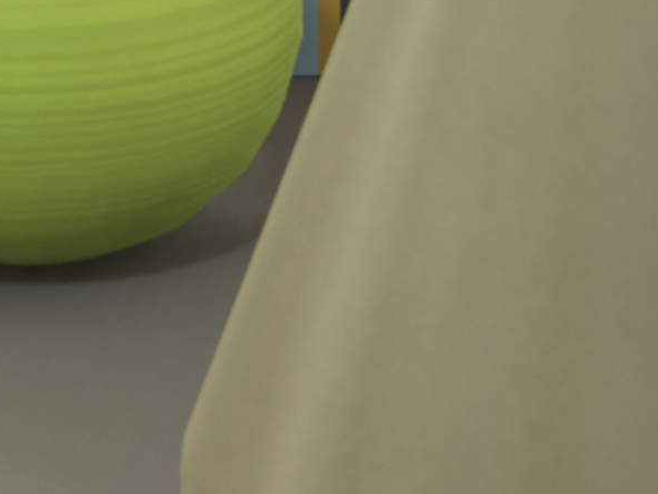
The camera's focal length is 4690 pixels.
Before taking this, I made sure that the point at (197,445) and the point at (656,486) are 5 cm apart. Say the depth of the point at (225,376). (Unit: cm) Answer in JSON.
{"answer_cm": 42.1}
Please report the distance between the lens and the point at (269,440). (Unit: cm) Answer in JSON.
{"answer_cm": 41}
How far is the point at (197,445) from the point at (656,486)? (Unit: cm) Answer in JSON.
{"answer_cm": 5}
